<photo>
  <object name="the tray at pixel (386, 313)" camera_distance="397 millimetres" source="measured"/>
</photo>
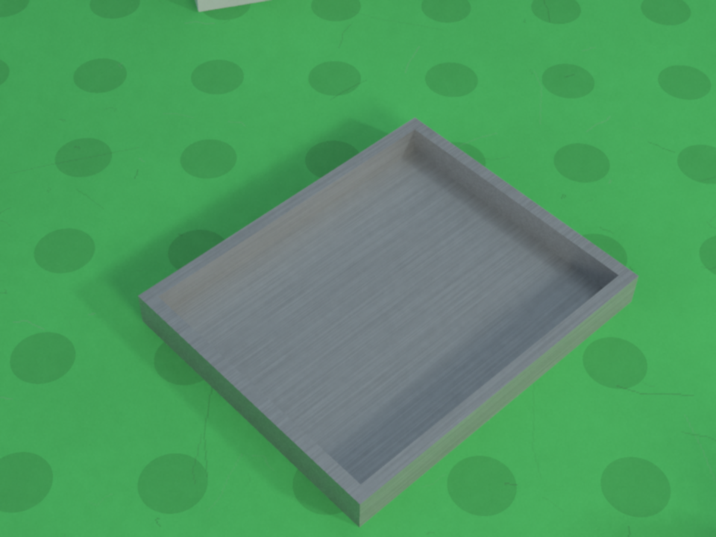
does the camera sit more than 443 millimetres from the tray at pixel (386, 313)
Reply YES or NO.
NO
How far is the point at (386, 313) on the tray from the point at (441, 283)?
~22 millimetres
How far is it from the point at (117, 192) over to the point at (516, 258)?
~138 millimetres
